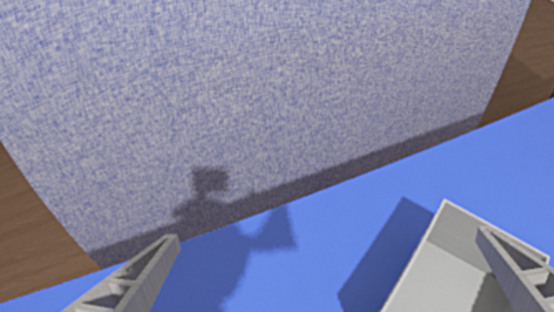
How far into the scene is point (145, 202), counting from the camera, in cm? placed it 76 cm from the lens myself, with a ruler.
76 cm
